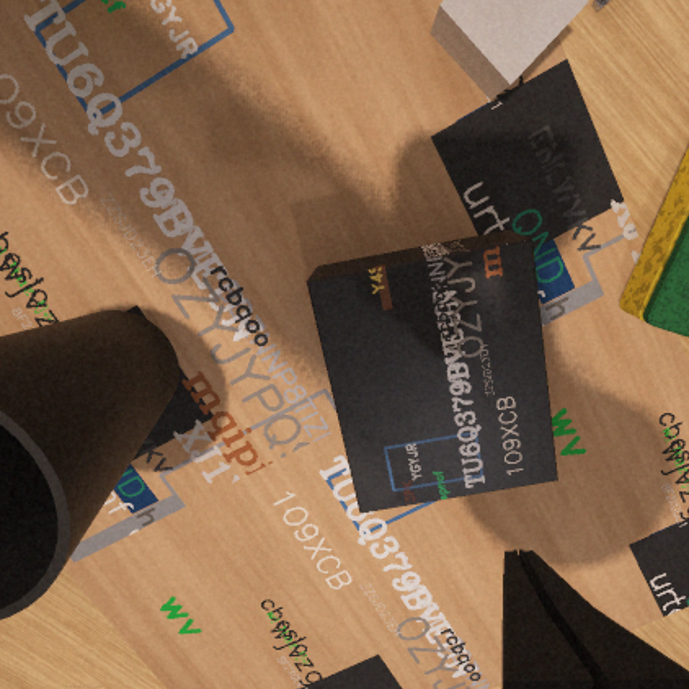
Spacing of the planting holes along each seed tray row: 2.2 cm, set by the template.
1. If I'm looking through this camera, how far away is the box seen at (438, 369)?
19.6 cm
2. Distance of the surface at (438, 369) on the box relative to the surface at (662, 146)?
12.7 cm
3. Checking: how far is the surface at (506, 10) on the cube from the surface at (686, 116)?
9.1 cm
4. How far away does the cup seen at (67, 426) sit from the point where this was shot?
14.8 cm
